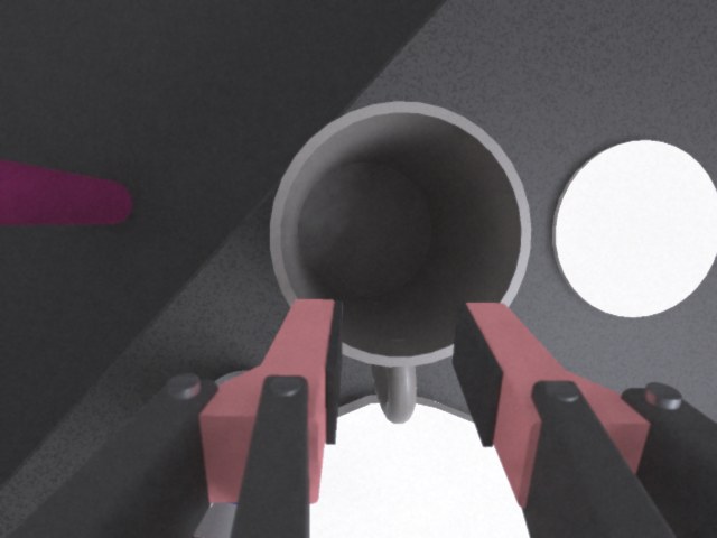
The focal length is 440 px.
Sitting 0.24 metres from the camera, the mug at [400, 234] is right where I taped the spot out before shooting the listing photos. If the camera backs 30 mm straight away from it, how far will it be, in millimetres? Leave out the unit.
270
